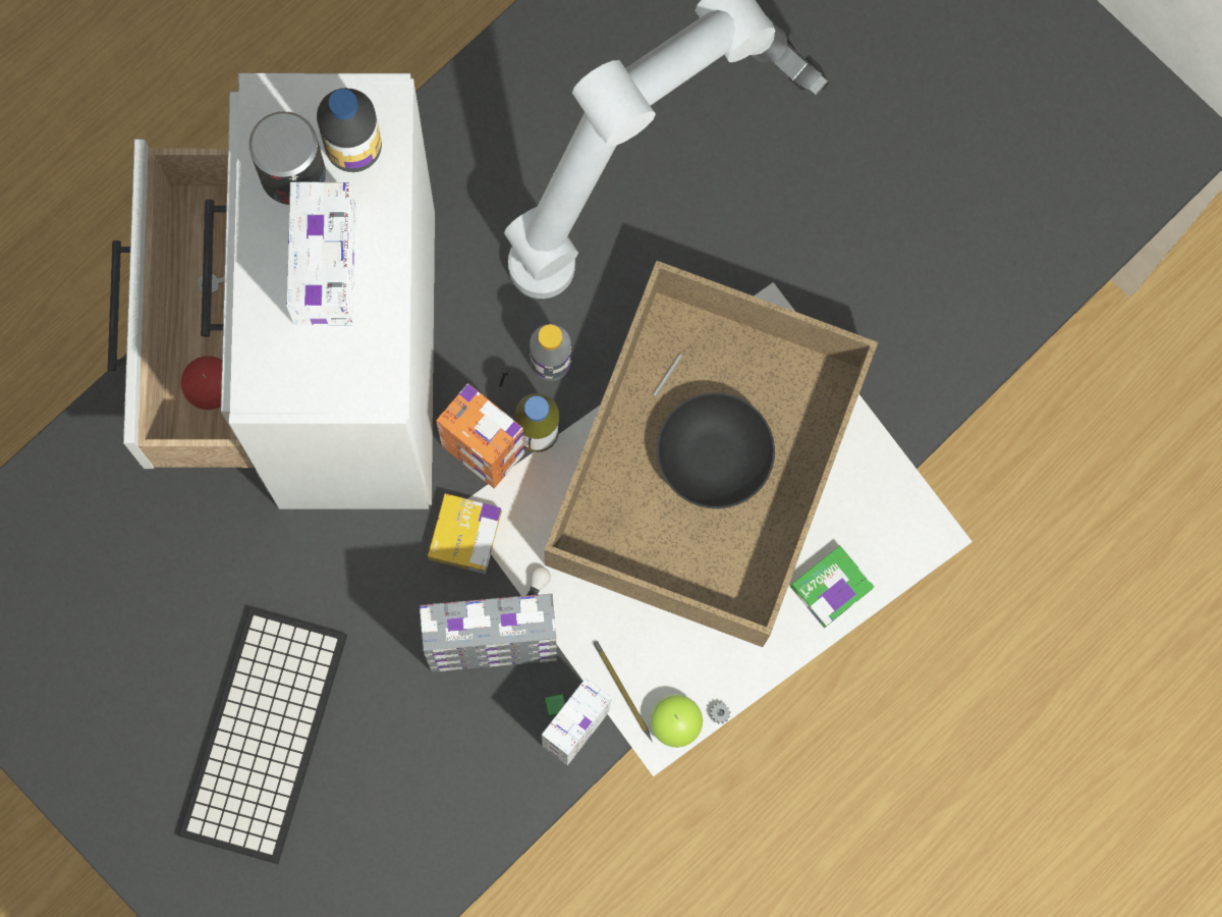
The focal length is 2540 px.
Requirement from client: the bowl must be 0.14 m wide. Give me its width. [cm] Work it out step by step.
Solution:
Depth ≈ 328.4 cm
Opposite edges: (657, 450), (774, 450)
Apparent size = 774 − 657 = 117 px
Actual size = depth × apparent size ÷ focal length = 328.4 × 117 ÷ 2540 = 15.1 cm
